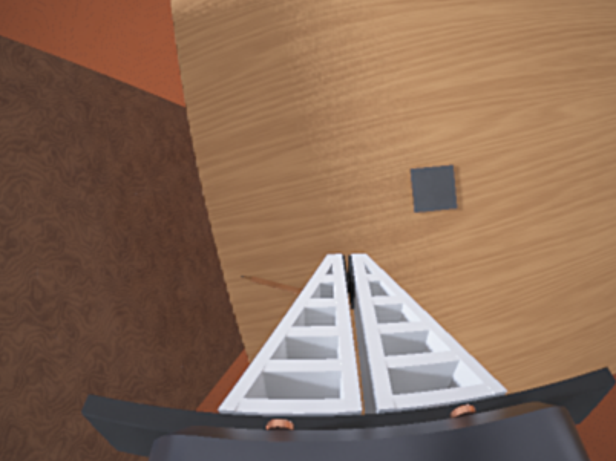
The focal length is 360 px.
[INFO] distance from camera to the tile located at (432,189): 0.386m.
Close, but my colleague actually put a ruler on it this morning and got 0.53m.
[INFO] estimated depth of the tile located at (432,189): 0.53m.
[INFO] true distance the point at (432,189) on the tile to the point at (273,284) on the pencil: 0.299m.
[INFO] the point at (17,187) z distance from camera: 0.513m.
